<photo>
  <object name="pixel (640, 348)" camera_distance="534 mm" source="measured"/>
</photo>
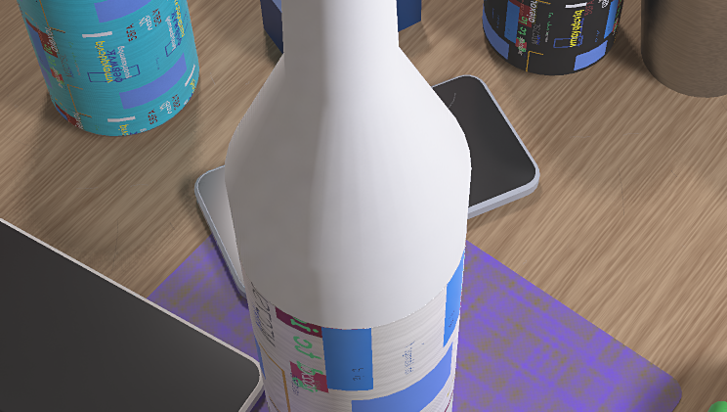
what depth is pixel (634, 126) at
The camera is separated from pixel (634, 126) by 591 mm.
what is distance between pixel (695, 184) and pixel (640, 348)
The direct distance between pixel (695, 184) and pixel (640, 348) works out to 82 mm.
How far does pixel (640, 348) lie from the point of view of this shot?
The camera is separated from pixel (640, 348) by 534 mm.
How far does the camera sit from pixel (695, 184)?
In camera coordinates, pixel (695, 184) has a depth of 574 mm.
